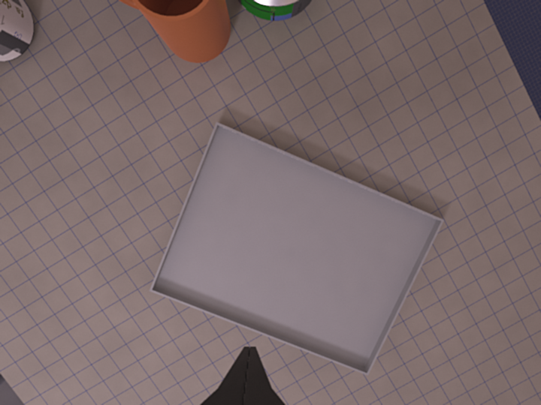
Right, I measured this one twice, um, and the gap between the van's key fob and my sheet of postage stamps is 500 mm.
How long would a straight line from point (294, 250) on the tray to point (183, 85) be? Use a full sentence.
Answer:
A string stretched from point (294, 250) on the tray to point (183, 85) would measure 200 mm.
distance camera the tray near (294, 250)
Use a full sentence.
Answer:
The camera sees the tray near (294, 250) at a depth of 313 mm.
